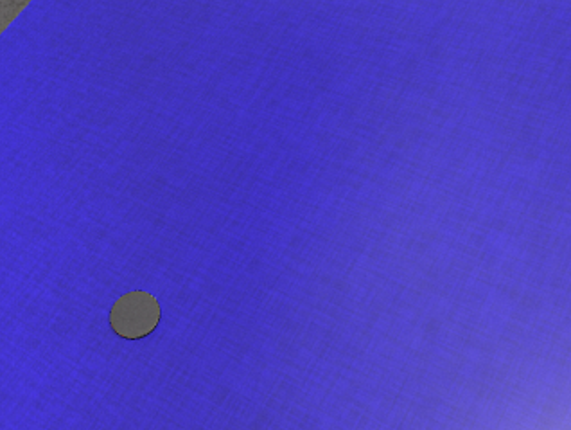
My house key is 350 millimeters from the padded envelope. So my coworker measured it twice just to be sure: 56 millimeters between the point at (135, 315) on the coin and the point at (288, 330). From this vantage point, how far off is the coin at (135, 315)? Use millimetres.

207 millimeters from the camera.

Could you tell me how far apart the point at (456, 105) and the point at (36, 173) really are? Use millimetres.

Straight line: 177 millimeters.

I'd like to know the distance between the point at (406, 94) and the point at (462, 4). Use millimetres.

Straight line: 55 millimeters.

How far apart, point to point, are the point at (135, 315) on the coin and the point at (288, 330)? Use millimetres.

56 millimeters

